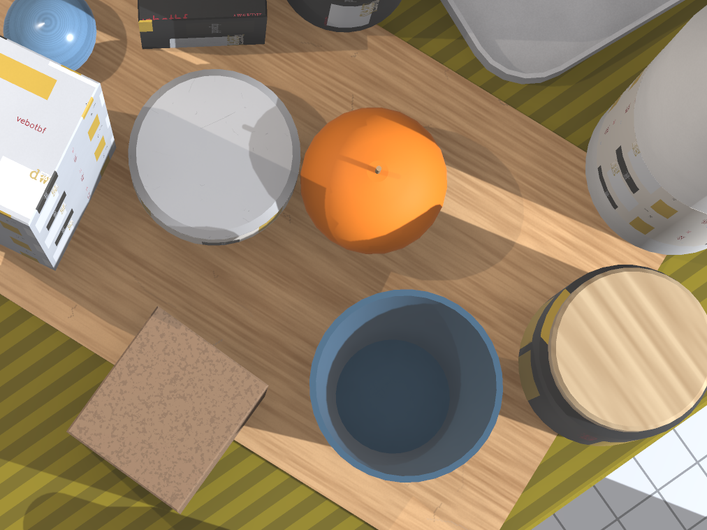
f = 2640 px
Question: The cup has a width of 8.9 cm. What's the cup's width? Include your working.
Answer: True size ≈ 8.9 cm (given)
So the width is 8.9 cm.
